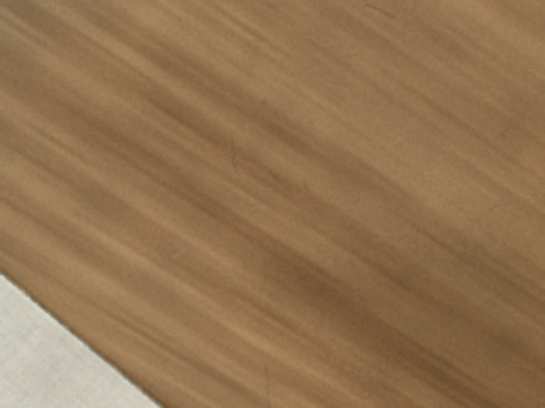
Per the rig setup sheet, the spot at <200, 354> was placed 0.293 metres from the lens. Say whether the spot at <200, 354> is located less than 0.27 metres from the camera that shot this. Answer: no
